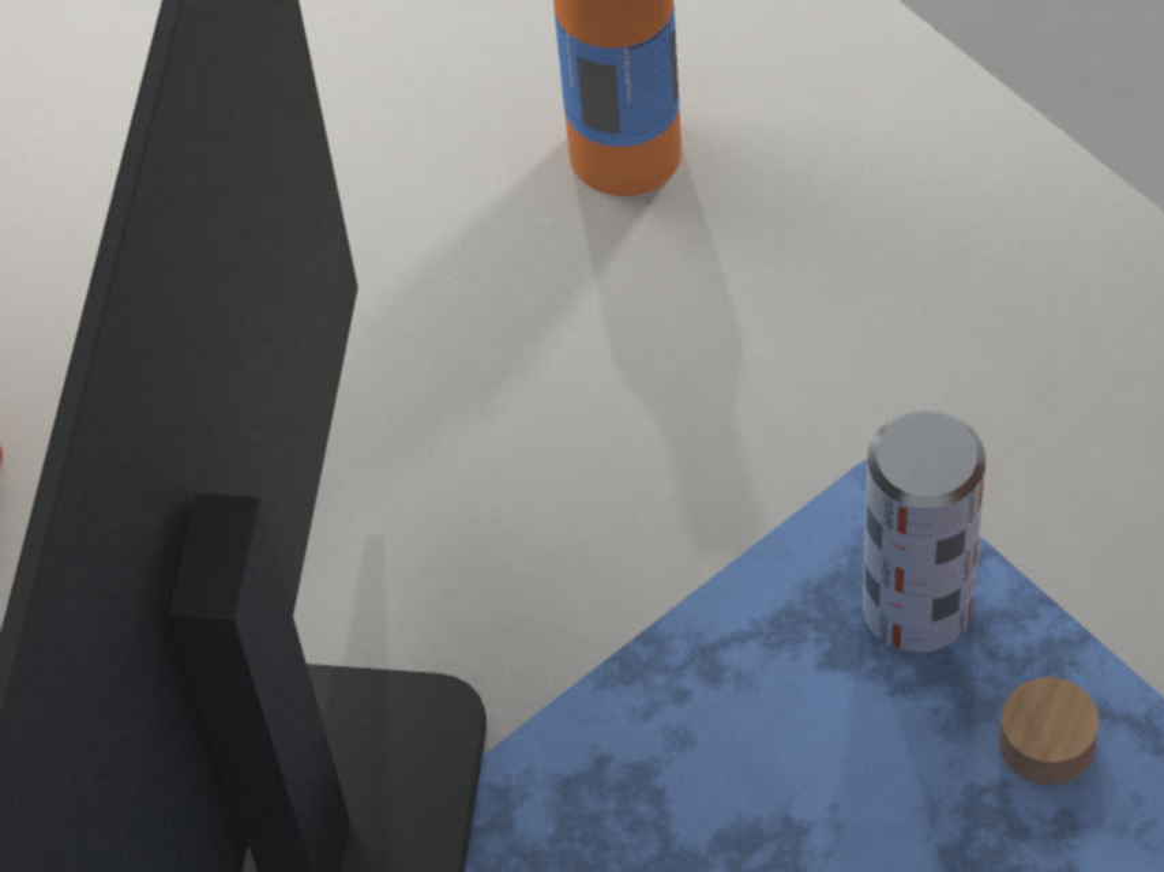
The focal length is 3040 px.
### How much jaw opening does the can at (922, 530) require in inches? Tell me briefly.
Around 2 inches, I'd say.

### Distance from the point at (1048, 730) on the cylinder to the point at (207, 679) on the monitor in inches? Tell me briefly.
It comes to 16.3 inches.

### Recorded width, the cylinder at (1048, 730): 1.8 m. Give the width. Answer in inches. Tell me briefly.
I think there's been a mix-up: it looks like 1.8 inches, not 1.8 m.

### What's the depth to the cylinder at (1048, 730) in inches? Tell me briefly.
55.3 inches or so.

